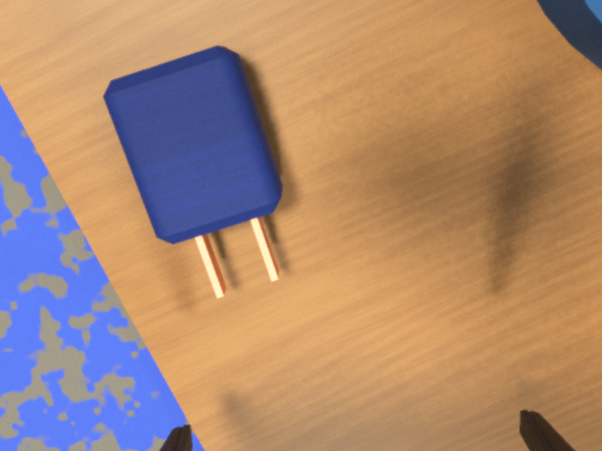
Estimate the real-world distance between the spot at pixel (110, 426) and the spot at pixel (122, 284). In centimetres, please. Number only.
3.9
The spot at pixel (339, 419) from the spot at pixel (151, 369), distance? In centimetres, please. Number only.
4.9
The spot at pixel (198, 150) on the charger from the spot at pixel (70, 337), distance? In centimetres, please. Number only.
6.6
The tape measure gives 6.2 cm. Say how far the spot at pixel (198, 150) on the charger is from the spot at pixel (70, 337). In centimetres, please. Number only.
6.2
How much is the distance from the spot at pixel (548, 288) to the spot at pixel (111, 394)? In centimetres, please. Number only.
10.5
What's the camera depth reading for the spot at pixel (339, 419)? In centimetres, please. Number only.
16.8
